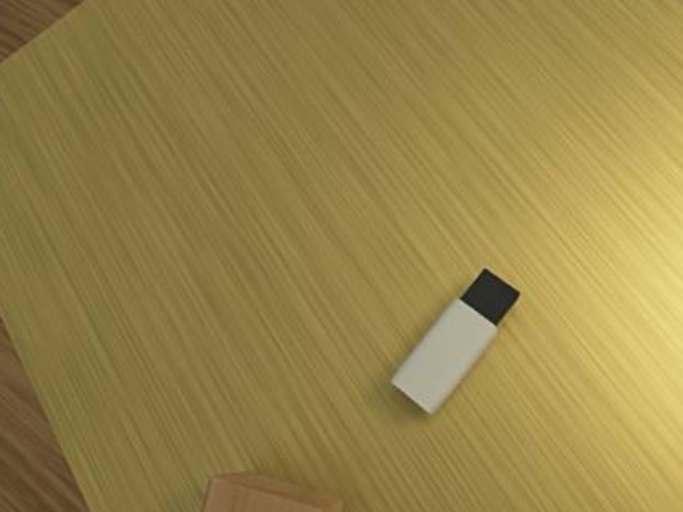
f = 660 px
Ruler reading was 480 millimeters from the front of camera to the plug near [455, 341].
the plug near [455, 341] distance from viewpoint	480 millimeters
